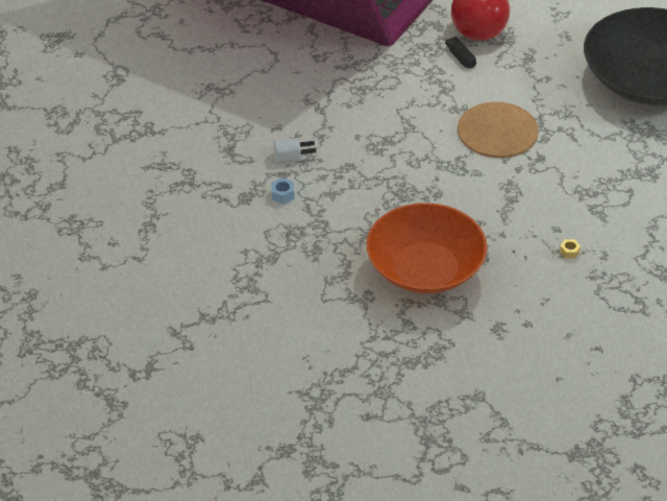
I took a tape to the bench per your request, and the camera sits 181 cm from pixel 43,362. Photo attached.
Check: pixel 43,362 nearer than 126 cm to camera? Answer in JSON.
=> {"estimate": false}
